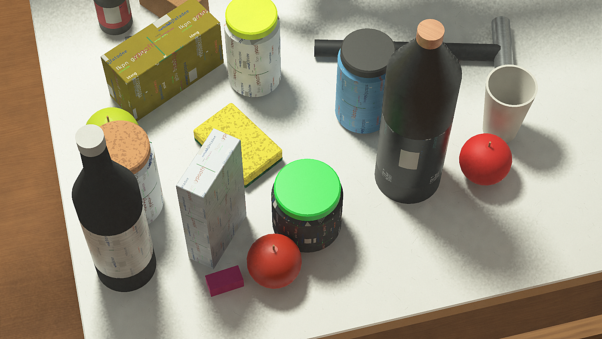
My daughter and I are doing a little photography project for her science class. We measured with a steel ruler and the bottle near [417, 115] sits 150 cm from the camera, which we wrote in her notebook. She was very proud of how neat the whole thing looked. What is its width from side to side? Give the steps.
Distance = 150.0 cm, as given
Endpoints: (381, 107), (454, 115)
Span in pixels = sqrt((454 - 381)^2 + (115 - 107)^2) = 73 px
Focal length: about 1140 px
Physical span = distance * span in pixels / focal length = 150.0 * 73 / 1140 = 9.6 cm
